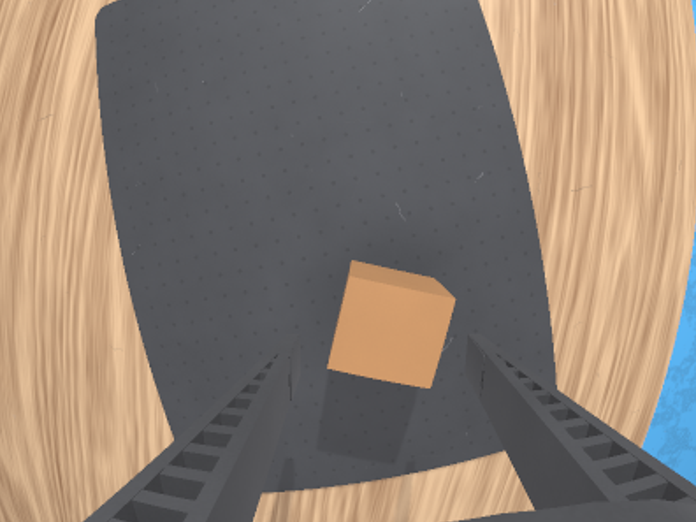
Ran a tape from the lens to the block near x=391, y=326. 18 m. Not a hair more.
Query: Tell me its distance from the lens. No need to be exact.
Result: That 18 m doesn't fit this picture. I'd estimate 18 cm.
